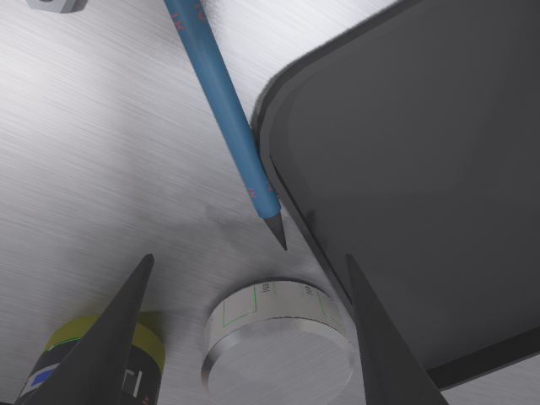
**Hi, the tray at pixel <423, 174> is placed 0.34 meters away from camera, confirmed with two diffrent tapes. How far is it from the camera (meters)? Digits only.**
0.34

